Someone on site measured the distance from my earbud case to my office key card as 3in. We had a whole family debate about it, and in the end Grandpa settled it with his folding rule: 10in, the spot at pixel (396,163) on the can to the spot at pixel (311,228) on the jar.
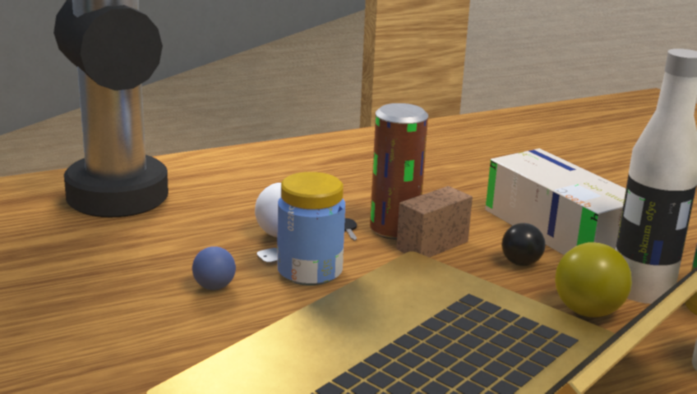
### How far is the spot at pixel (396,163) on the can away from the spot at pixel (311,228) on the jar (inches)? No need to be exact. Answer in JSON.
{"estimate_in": 10}

